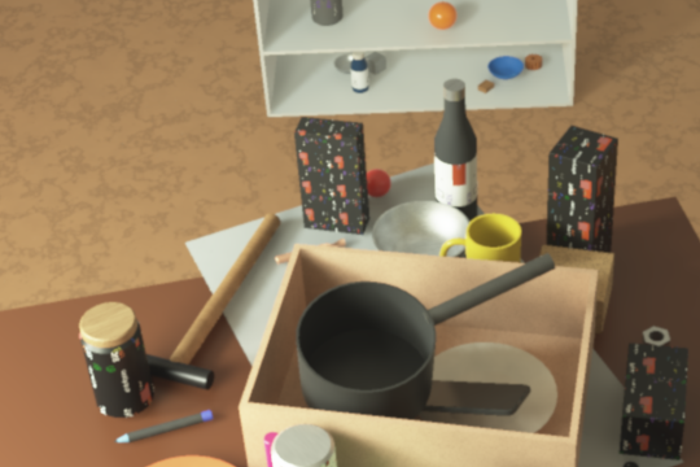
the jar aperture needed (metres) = 0.08
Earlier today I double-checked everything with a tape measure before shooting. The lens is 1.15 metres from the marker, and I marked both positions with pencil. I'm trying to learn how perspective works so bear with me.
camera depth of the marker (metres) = 1.15
